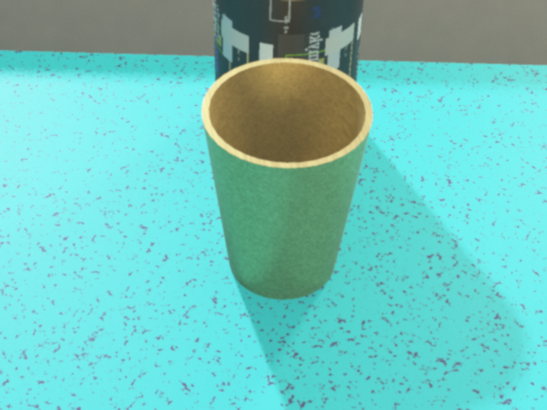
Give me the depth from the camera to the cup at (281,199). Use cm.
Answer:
48.7 centimeters
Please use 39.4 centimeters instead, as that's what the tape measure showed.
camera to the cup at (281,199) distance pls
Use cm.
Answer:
39.4 centimeters
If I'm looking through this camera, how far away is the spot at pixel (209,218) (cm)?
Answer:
47 centimeters
